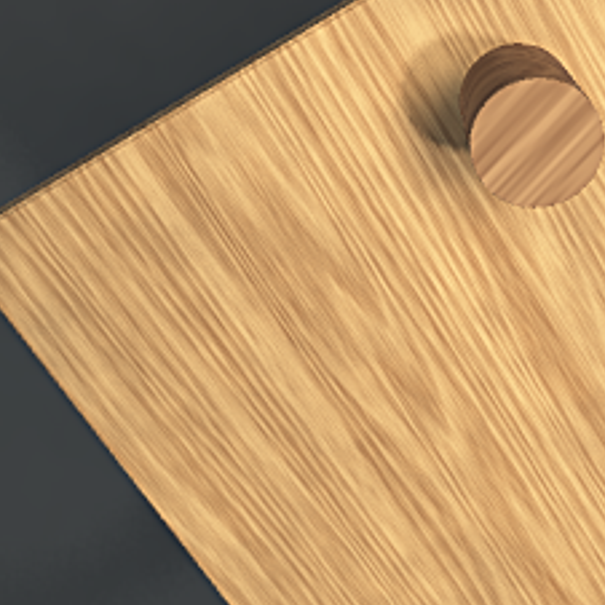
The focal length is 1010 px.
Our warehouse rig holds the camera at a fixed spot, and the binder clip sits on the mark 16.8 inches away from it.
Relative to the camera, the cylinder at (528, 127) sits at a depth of 12.4 inches.
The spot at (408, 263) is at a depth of 16 inches.
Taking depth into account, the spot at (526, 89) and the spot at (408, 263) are 4.4 inches apart.
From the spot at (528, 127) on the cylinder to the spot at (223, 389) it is 7.3 inches.
